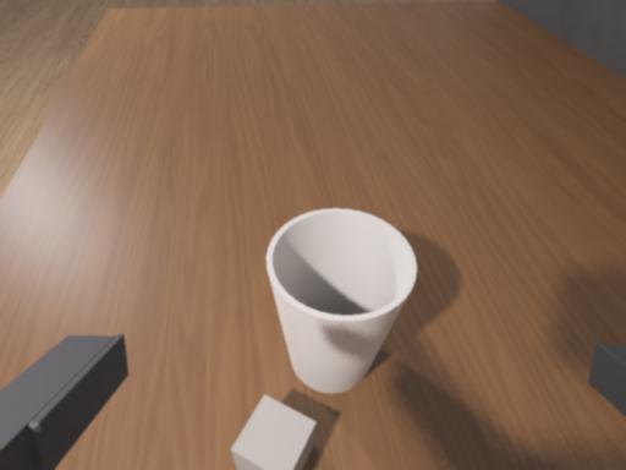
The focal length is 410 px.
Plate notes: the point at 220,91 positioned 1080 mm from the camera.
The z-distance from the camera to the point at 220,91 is 1080 mm.
